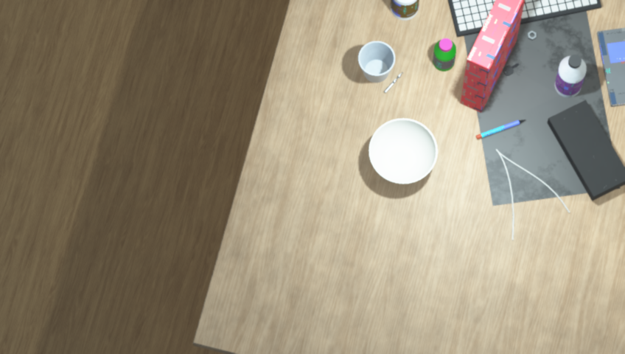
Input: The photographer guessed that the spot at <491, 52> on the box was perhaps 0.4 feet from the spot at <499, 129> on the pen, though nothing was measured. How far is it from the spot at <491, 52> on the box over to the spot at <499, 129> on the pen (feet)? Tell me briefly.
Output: ~1 foot
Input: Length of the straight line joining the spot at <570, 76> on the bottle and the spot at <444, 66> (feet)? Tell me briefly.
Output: About 1 foot, straight-line.
